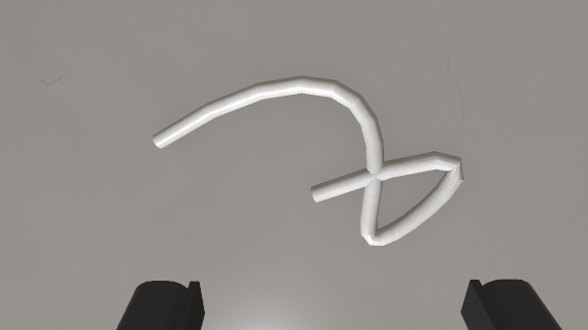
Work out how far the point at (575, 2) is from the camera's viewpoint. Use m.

0.125 m.

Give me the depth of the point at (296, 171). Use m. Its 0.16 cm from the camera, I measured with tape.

Roughly 0.159 m. The 0.16 cm figure must have the wrong number or unit.

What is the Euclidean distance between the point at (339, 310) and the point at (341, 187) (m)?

0.059 m.

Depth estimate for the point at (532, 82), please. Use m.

0.133 m.

